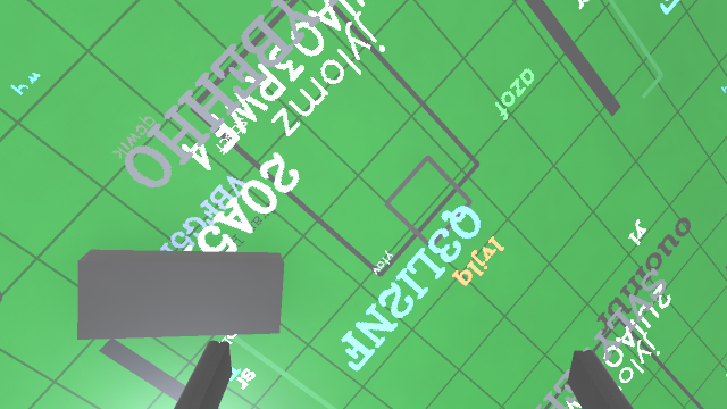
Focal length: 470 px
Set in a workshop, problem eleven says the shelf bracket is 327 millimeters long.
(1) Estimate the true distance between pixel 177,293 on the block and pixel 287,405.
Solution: 104 millimeters
